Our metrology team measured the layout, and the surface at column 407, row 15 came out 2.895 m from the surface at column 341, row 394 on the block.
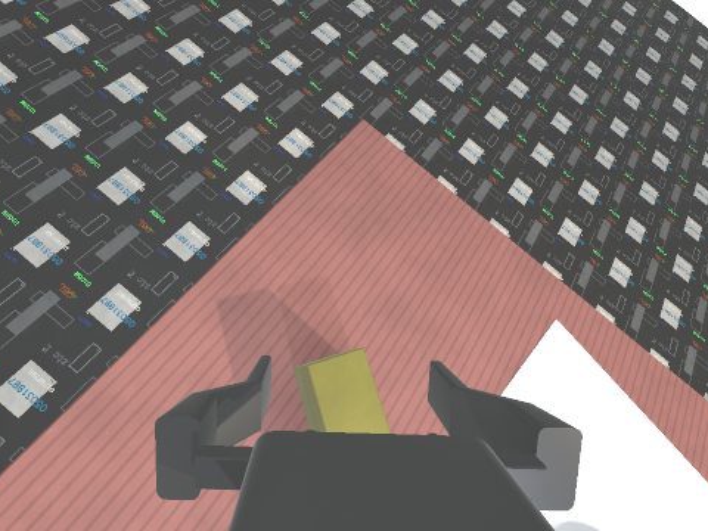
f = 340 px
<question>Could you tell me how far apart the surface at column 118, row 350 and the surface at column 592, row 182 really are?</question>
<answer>About 2.978 m.</answer>
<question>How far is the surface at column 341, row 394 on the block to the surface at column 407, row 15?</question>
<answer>2.895 m.</answer>
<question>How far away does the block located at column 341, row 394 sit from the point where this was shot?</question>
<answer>About 0.306 m.</answer>
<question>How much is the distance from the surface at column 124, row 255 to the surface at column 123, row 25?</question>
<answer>About 1.323 m.</answer>
